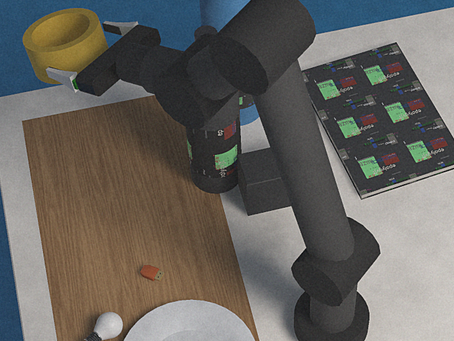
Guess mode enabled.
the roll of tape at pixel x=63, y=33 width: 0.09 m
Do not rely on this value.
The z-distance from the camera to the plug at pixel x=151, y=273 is 1.6 m.
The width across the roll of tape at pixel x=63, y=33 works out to 0.1 m.
